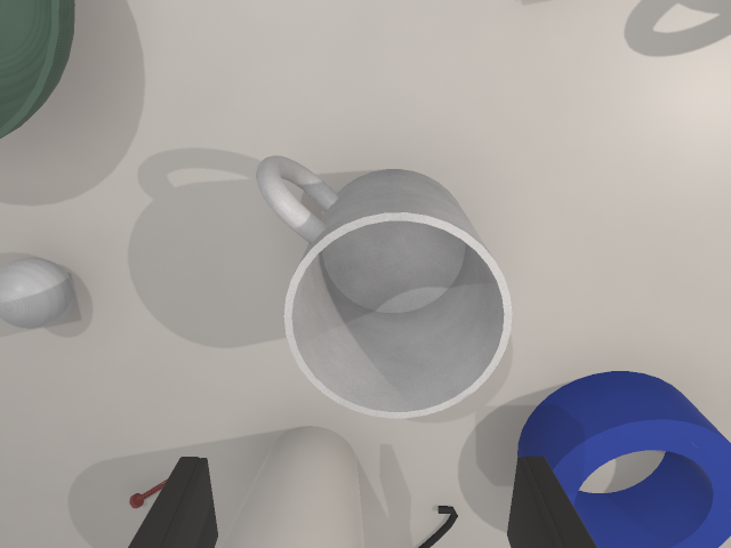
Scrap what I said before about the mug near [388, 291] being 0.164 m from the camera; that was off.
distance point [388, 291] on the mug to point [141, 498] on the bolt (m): 0.231
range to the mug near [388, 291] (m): 0.291
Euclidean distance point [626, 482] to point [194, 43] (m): 0.375
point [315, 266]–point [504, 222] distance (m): 0.107
